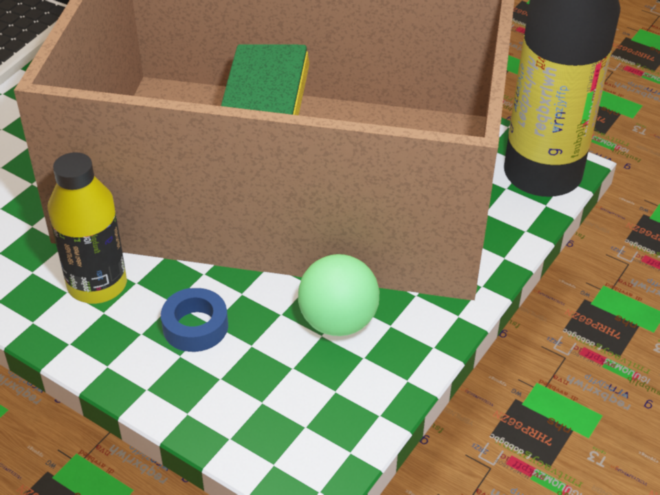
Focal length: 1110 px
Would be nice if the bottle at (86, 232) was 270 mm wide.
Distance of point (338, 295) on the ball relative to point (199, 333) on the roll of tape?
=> 119 mm.
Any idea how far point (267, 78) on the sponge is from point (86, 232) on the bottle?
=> 238 mm.
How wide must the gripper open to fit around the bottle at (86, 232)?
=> 51 mm.
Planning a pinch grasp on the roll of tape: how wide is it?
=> 53 mm.
